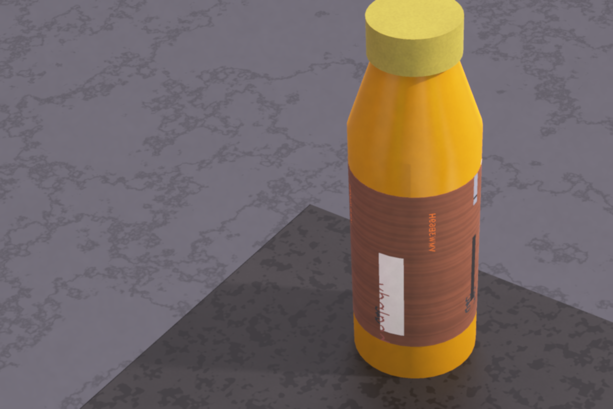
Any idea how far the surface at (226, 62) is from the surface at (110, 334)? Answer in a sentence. The vector from the surface at (226, 62) to the surface at (110, 334) has a length of 26.5 in.
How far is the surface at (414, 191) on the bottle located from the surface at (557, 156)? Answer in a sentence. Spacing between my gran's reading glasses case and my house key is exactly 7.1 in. Measured in 3D, the distance from the surface at (414, 191) on the bottle to the surface at (557, 156) is 66.1 in.
